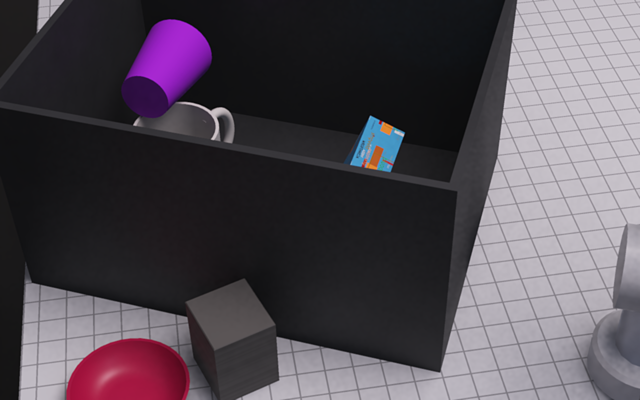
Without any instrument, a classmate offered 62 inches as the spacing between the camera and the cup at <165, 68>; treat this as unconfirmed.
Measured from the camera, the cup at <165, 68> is 41 inches away.
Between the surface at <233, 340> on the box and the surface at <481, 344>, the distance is 9 inches.
